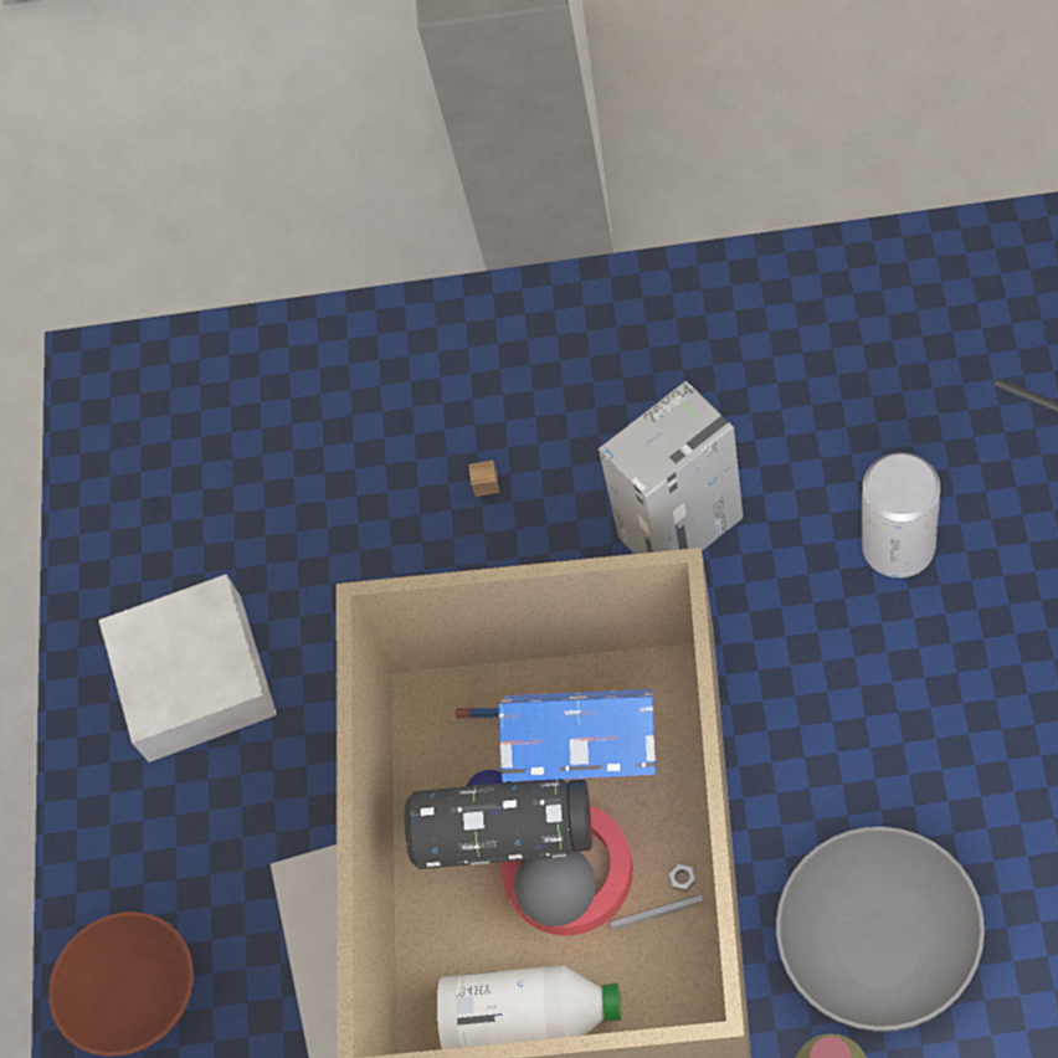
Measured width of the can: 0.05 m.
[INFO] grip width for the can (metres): 0.05
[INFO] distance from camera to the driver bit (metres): 1.4
